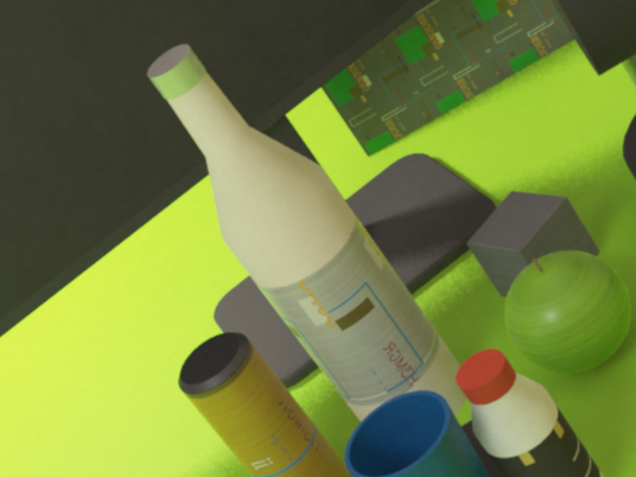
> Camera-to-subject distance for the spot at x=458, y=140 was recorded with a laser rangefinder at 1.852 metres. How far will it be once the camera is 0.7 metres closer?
1.152 metres
